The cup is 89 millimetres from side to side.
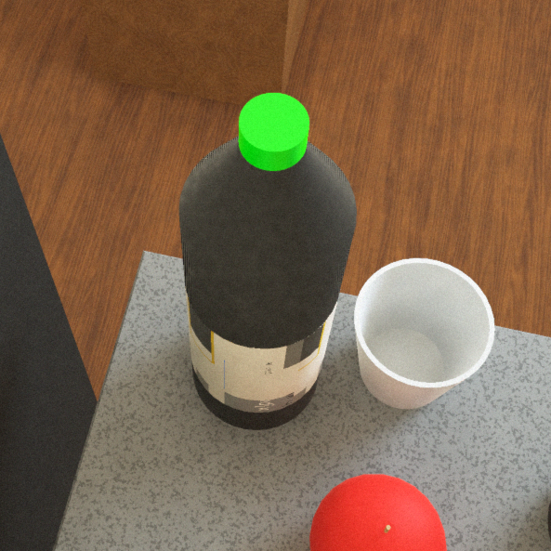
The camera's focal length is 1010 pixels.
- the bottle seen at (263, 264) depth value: 469 millimetres
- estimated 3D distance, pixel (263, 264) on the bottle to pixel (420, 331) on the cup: 273 millimetres
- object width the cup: 89 millimetres
